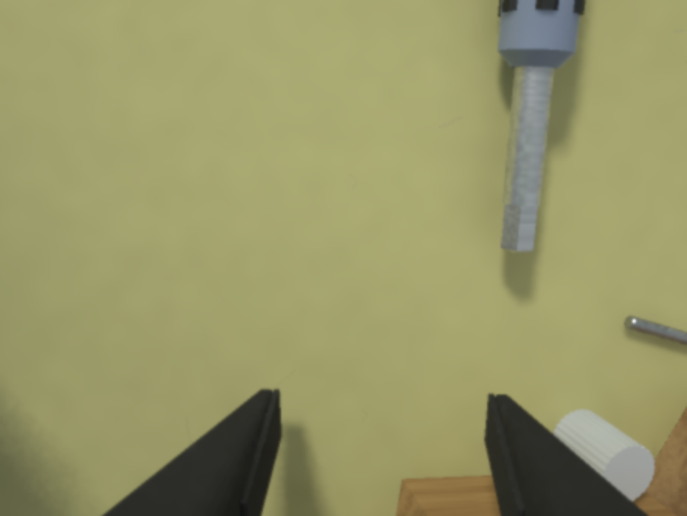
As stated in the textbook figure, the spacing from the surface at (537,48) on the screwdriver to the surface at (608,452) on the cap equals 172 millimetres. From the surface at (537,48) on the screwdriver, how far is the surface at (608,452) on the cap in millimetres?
172 millimetres
